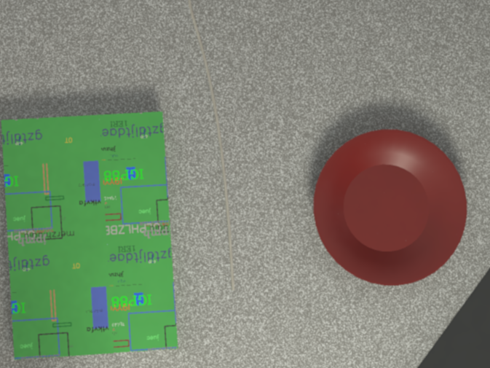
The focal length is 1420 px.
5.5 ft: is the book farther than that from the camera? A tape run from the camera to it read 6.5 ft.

Yes

